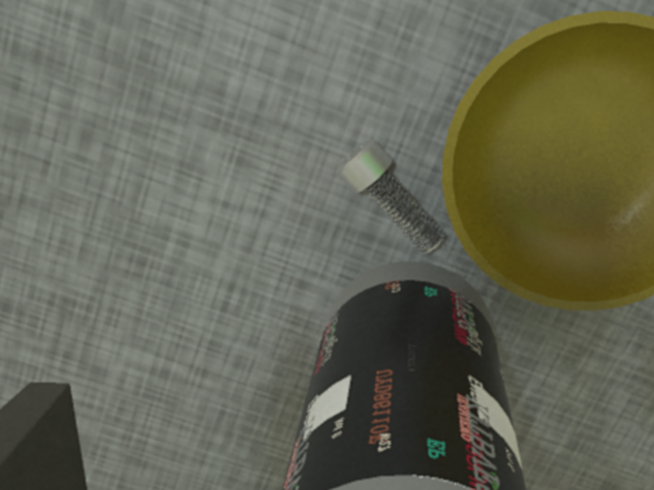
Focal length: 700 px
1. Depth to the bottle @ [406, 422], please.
Close to 15.2 centimeters.
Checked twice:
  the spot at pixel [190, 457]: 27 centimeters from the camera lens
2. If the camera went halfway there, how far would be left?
Going by the figure you gave, it's 13.5 centimeters.
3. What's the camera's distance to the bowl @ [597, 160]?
20.5 centimeters from the camera.
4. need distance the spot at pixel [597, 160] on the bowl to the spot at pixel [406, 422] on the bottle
It comes to 10.7 centimeters.
